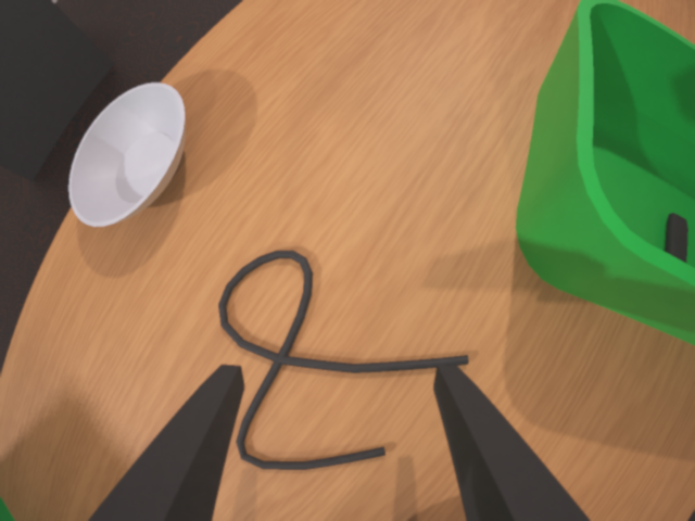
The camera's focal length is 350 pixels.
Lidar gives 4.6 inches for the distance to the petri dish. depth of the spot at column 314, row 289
Somewhere near 7.9 inches.
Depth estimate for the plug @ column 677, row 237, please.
Approximately 6.2 inches.
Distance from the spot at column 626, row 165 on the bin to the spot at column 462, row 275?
Estimated: 5.9 inches.
